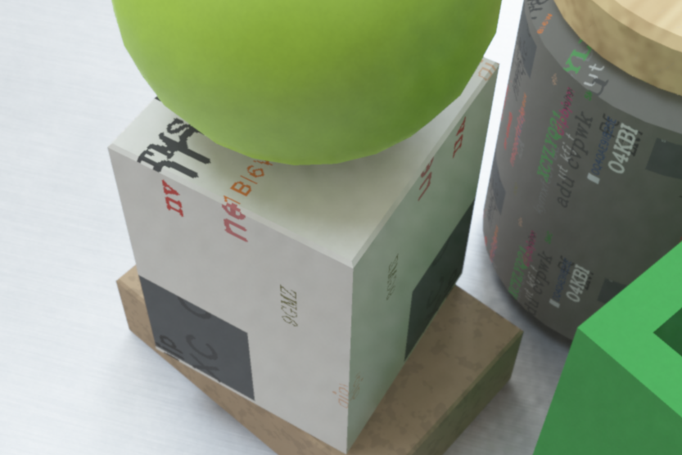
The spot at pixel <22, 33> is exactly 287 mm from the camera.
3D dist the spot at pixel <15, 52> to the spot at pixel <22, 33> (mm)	7
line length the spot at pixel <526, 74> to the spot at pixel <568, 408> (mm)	75
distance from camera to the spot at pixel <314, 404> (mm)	186
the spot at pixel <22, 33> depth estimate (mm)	287
